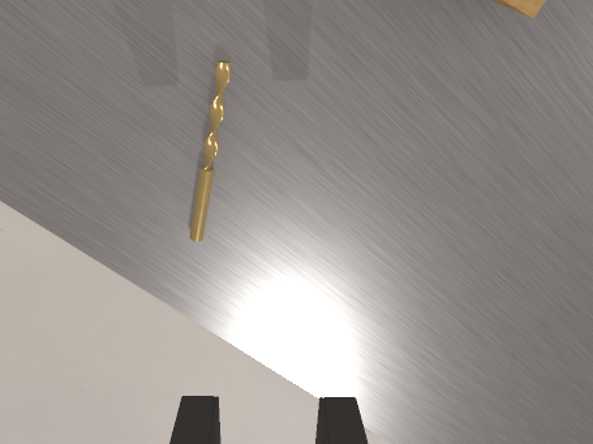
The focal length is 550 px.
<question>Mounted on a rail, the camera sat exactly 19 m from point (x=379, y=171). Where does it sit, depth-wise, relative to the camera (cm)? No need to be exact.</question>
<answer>19 m can't be right. It looks like about 19 cm.</answer>
